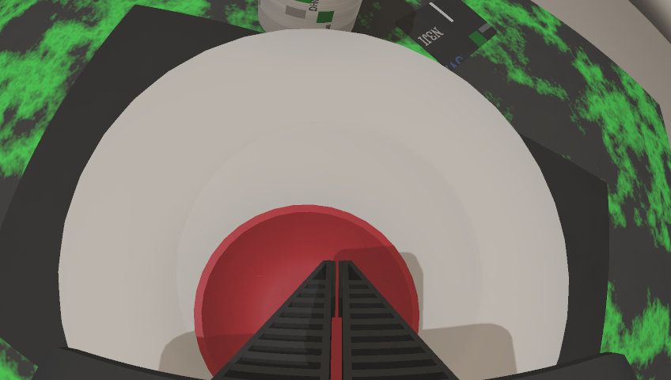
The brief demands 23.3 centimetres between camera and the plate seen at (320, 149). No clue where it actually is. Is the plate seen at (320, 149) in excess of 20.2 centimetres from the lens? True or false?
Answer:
false
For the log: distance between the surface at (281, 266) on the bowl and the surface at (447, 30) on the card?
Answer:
20.7 centimetres
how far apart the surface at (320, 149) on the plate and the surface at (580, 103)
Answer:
24.6 centimetres
